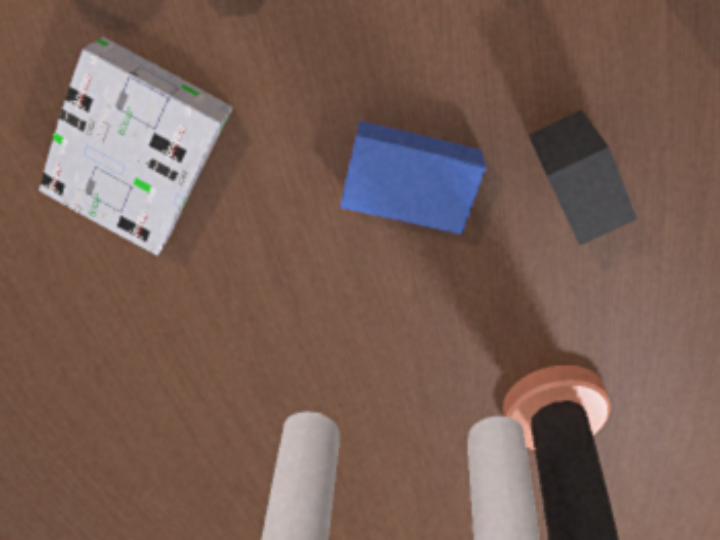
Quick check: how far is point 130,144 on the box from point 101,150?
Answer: 0.8 inches
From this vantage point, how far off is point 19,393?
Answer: 20.7 inches
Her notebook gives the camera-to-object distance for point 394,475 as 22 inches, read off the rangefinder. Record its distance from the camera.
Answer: 22 inches
